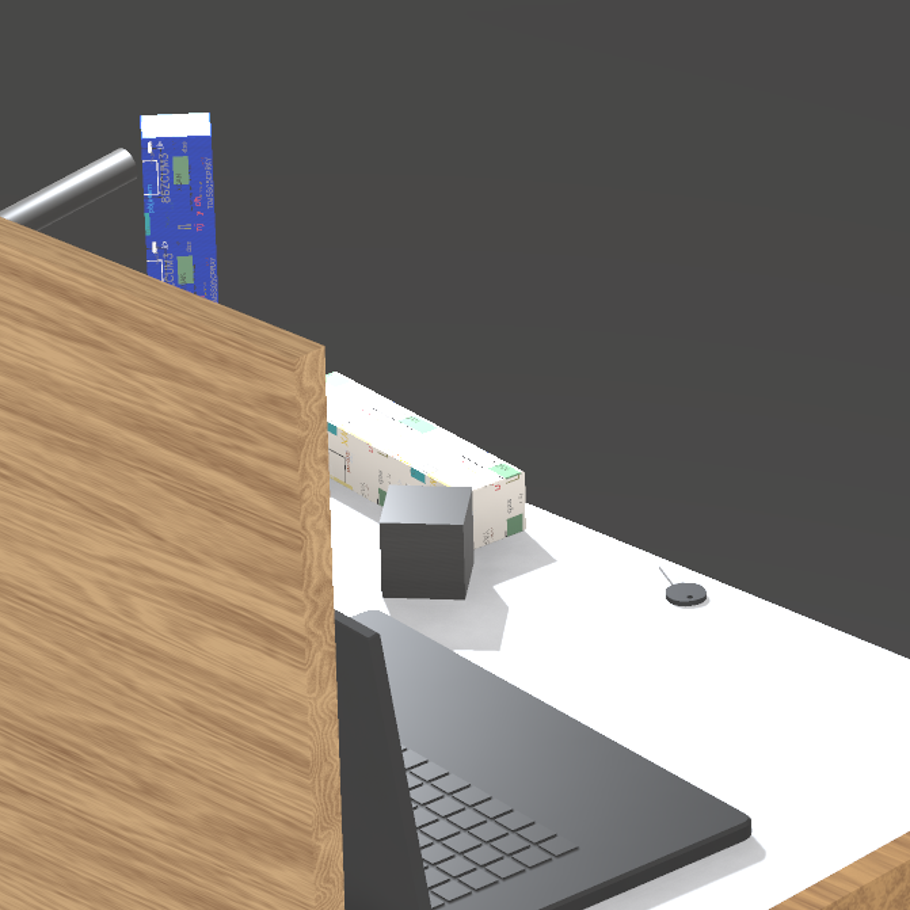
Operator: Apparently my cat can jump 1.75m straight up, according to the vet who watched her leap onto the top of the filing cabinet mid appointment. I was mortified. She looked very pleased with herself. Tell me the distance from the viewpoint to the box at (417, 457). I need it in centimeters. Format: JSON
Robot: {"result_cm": 435}
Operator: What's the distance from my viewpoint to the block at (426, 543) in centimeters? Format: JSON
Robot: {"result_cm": 426}
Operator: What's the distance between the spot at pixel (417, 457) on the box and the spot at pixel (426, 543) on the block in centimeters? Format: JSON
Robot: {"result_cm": 11}
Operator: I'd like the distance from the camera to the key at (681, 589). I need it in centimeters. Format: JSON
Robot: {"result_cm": 427}
